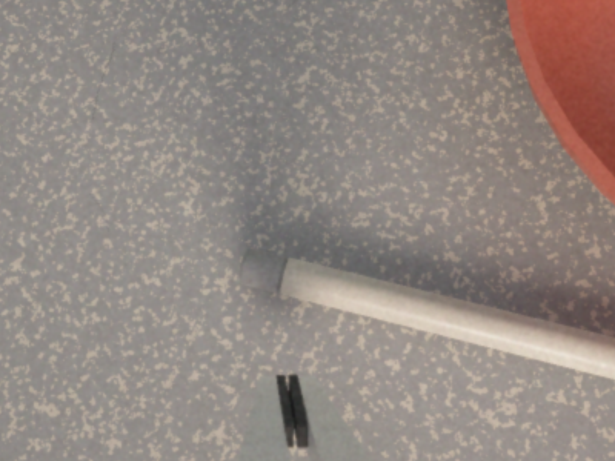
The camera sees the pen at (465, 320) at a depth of 16 cm.
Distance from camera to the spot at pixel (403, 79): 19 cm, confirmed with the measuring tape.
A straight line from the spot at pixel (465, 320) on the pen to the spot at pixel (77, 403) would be 10 cm long.
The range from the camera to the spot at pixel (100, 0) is 19.7 cm.
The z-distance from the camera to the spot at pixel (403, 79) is 19 cm.
